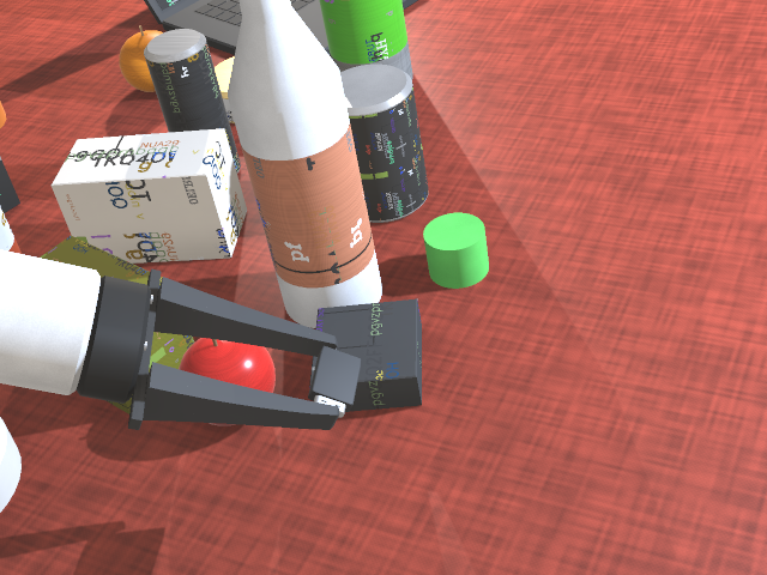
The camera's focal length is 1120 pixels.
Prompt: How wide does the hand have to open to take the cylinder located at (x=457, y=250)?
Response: Maybe 0.044 metres.

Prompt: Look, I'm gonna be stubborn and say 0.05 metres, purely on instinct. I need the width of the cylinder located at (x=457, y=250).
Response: Just about 0.044 metres.

